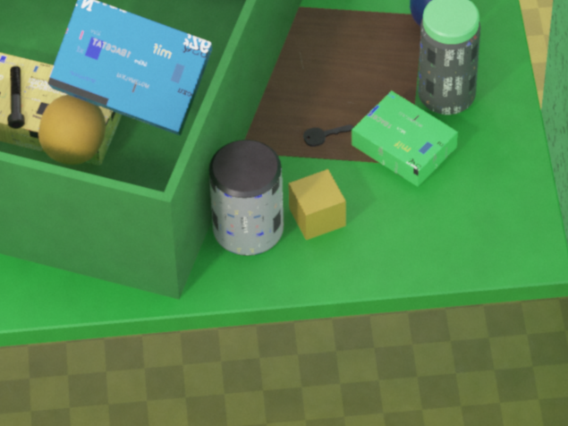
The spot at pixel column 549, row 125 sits 3.62 metres from the camera.
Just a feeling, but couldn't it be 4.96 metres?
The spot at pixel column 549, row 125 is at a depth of 3.62 metres.
